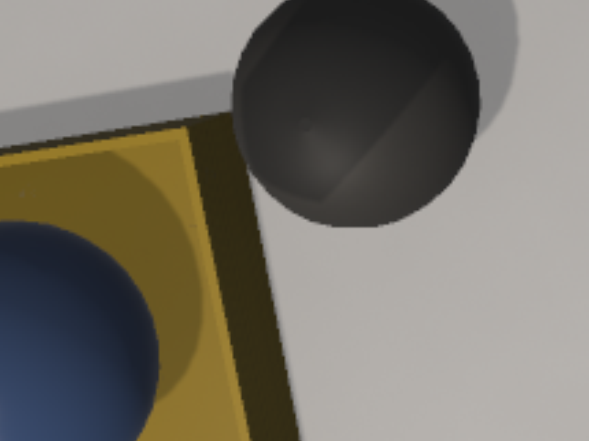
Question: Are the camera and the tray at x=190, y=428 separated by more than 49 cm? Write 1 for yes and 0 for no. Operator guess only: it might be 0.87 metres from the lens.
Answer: 0

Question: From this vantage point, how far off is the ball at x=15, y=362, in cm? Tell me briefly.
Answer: It's about 24.2 cm away.

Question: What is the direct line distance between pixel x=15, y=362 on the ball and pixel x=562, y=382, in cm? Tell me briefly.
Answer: It's about 10.1 cm.

